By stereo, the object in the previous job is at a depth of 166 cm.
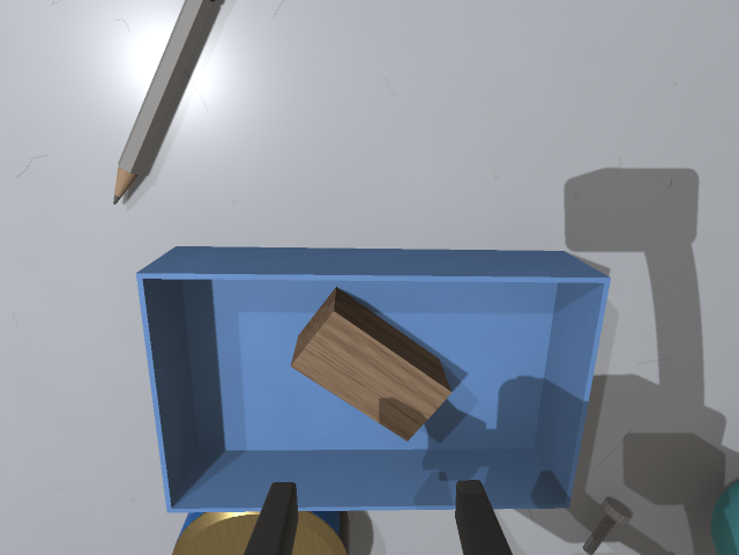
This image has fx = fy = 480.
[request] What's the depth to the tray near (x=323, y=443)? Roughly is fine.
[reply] about 24 cm
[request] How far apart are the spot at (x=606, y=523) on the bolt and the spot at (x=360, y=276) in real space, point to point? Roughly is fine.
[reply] about 20 cm
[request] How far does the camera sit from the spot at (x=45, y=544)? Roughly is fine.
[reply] about 26 cm
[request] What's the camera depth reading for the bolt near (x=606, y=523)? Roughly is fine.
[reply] about 26 cm
